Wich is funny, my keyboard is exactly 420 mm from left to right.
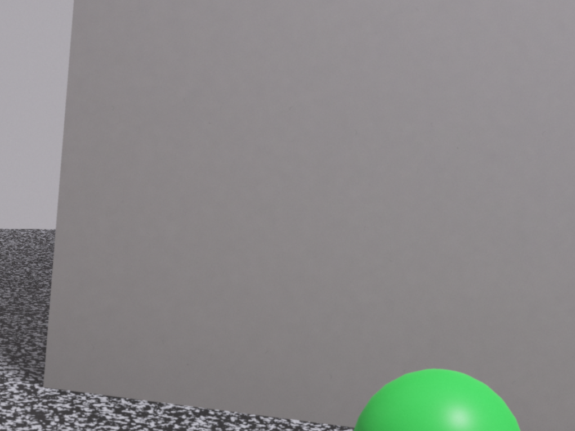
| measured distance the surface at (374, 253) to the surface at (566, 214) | 83 mm |
